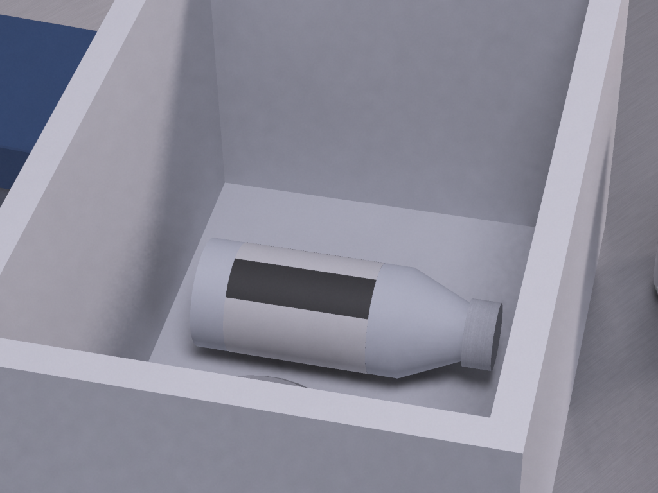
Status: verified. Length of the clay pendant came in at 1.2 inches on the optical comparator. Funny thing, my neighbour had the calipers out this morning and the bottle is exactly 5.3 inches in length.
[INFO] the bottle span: 5.3 inches
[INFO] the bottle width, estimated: 1.9 inches
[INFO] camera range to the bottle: 31.9 inches
